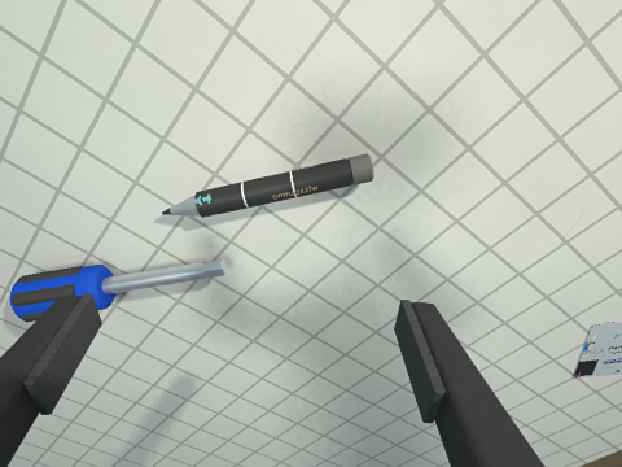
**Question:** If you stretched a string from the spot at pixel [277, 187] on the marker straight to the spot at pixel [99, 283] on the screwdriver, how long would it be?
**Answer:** Roughly 108 millimetres.

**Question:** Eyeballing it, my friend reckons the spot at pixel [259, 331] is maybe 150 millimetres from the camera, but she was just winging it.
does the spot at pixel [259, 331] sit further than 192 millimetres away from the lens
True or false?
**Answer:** True.

